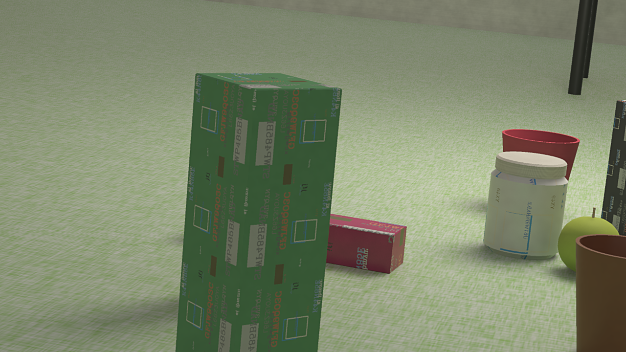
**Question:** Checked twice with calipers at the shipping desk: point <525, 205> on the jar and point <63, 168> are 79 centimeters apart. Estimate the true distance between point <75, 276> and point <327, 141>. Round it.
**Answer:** It comes to 49 centimeters.

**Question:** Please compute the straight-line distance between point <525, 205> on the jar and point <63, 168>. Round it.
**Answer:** It comes to 79 centimeters.

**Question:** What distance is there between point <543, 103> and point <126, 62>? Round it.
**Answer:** 116 centimeters

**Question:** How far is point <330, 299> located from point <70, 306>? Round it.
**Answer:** I get 31 centimeters.

